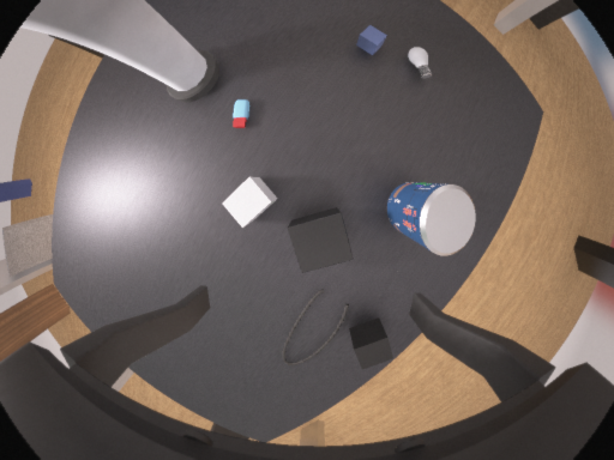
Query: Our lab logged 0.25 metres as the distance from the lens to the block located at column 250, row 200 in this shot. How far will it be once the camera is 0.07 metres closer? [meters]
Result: 0.18 metres
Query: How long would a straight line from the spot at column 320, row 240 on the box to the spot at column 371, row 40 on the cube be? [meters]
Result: 0.289 metres
